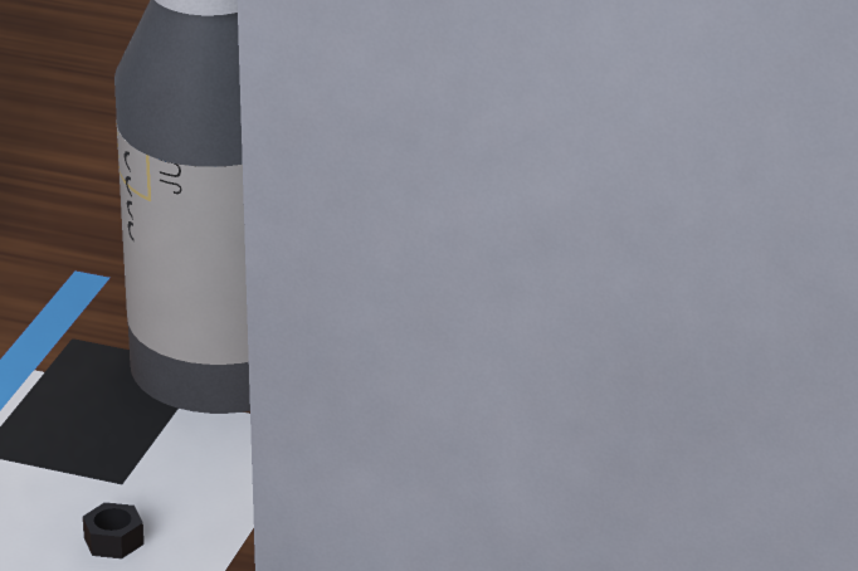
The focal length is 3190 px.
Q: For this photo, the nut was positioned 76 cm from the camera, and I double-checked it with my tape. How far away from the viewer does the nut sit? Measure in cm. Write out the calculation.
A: Distance: about 76.0 cm, as given
Answer: 76.0 cm
